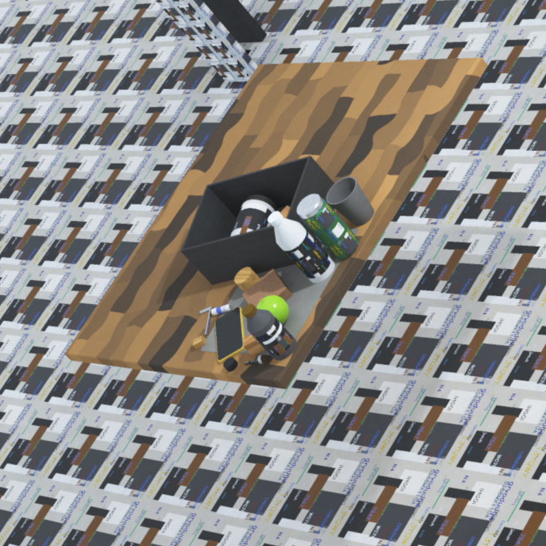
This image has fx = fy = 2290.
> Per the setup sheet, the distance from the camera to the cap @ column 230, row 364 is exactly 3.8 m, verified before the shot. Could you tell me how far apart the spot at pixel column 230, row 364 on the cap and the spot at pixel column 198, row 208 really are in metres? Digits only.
0.35
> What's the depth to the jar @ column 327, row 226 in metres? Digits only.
3.78
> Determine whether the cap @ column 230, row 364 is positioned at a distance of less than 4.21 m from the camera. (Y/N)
Y
